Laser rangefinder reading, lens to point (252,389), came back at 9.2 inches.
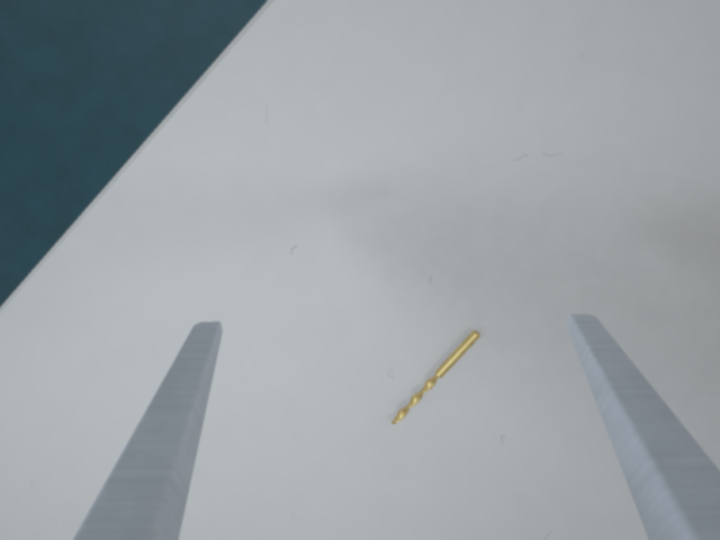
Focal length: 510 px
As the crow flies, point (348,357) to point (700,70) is 6.8 inches.
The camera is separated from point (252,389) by 9.2 inches.
